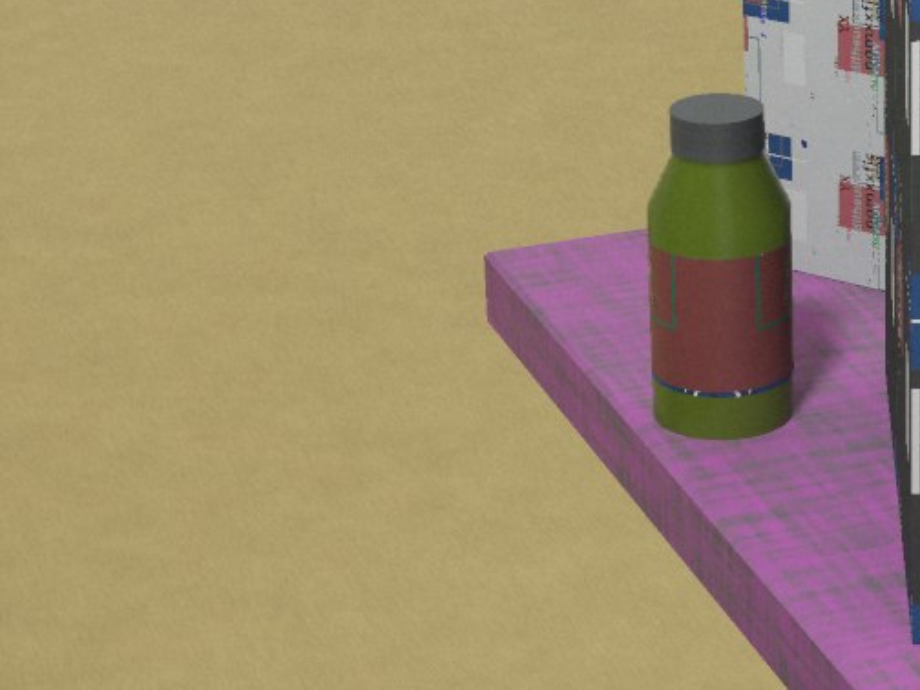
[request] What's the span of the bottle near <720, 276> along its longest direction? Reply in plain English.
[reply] The true length of the bottle near <720, 276>, not its pixel size, is 111 mm.
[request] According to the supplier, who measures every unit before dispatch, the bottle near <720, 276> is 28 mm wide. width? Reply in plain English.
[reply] The width of the bottle near <720, 276> is 28 mm.
